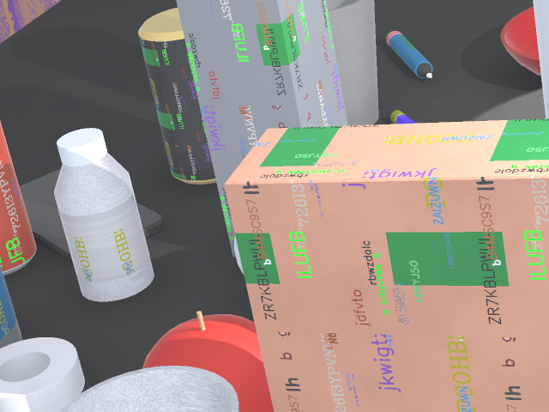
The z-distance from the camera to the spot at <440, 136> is 59.3 centimeters.
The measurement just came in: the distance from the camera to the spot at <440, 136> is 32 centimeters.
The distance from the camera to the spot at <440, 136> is 32 centimeters.
